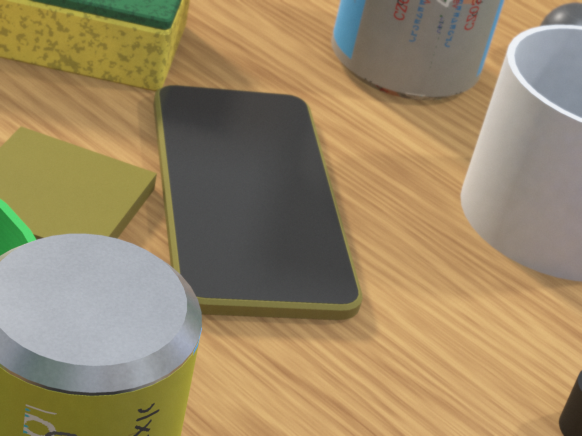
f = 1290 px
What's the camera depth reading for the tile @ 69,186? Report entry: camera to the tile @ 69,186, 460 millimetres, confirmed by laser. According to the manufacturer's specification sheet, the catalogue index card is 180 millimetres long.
460 millimetres from the camera.
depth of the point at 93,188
The depth is 462 millimetres.
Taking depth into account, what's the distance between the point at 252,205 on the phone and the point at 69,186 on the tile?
It comes to 66 millimetres.
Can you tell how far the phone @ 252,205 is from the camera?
The depth is 472 millimetres.
